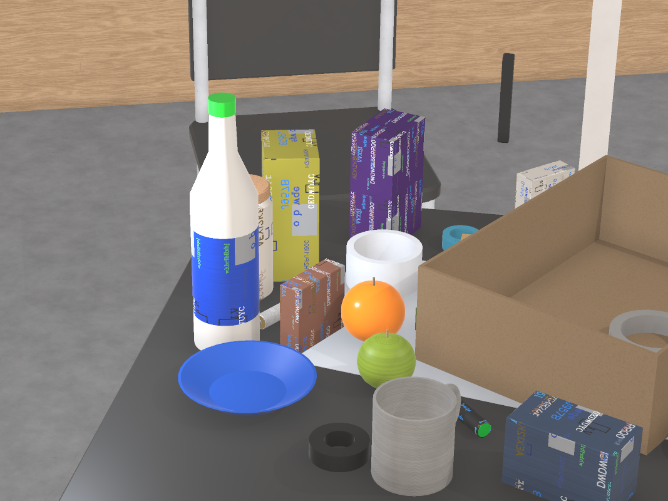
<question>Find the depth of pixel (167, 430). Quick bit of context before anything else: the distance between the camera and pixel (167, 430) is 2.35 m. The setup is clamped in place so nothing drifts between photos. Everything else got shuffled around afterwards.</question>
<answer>From what you told me, 2.35 m.</answer>
